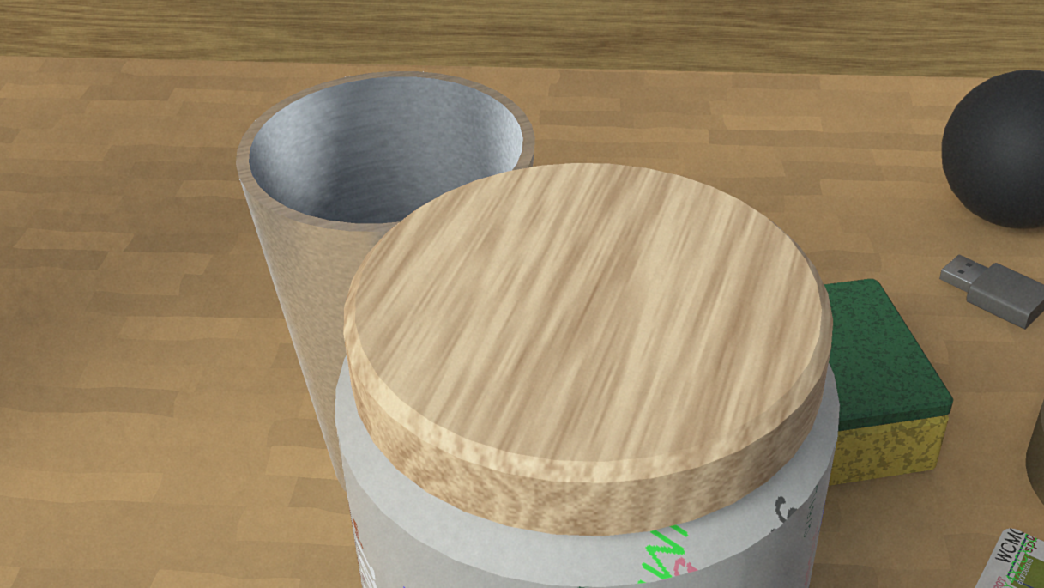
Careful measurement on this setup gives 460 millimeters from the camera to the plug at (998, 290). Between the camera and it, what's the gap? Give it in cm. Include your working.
Distance from the camera = 46.0 cm, as given
Answer: 46.0 cm
